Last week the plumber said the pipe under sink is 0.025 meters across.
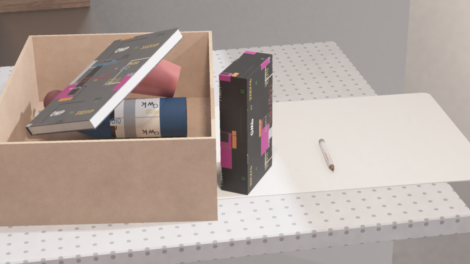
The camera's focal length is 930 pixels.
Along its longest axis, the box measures 0.2 meters.
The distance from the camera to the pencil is 1.36 meters.
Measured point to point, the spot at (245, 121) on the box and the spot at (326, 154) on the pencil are 0.19 meters apart.
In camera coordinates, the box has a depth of 1.22 meters.
